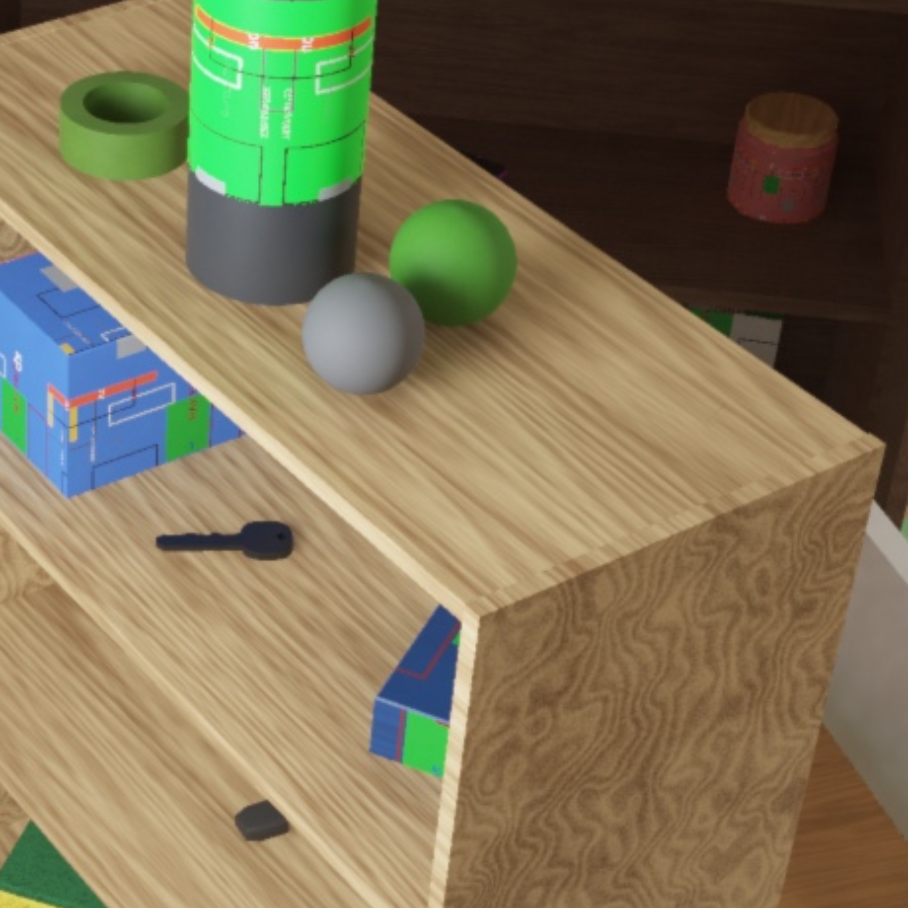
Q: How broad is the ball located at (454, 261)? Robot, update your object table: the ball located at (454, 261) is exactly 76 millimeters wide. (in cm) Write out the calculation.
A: True size ≈ 7.6 cm (from the question)
No estimate is needed, so the answer is 7.6 cm.
